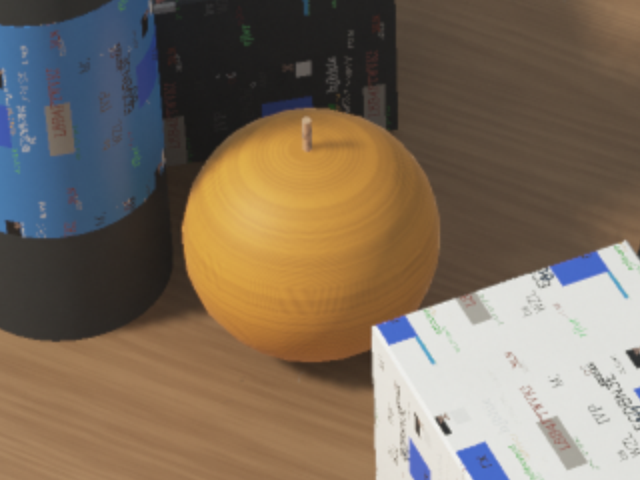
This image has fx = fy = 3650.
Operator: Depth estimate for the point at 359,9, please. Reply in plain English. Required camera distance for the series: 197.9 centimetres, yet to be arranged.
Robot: Around 102.4 centimetres.
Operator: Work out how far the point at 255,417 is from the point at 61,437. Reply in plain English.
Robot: It comes to 5.2 centimetres.
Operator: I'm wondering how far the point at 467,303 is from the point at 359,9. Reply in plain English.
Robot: Somewhere around 15.7 centimetres.
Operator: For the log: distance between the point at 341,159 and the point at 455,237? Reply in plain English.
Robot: Around 7.8 centimetres.
